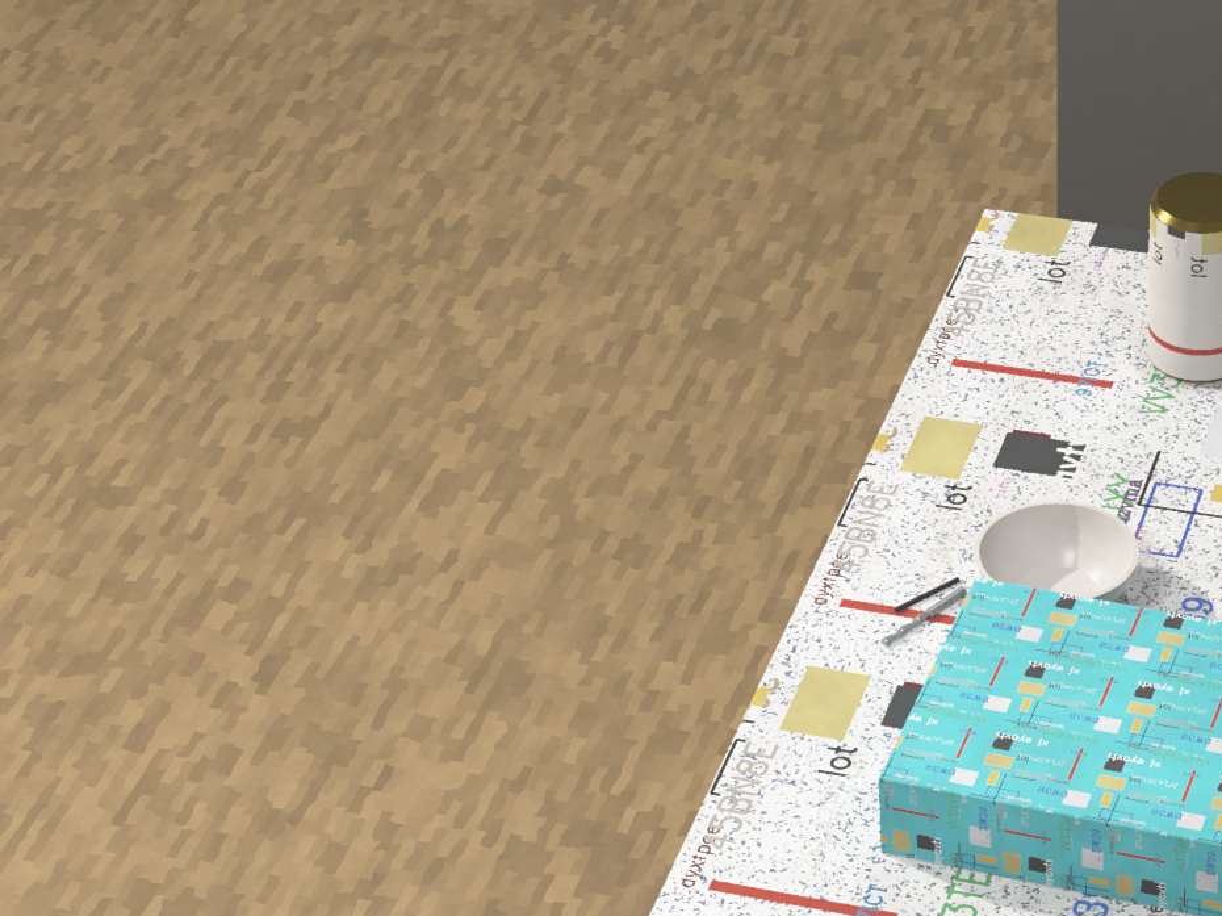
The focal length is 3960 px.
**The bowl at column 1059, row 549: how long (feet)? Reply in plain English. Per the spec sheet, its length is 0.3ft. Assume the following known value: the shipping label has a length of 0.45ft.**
0.3ft end to end.

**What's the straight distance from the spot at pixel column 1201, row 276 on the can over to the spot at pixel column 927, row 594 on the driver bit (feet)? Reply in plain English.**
Straight line: 0.9ft.

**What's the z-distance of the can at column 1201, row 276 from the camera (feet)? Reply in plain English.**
That's 7.8ft.

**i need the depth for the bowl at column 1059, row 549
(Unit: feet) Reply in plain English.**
Depth: 7.5ft.

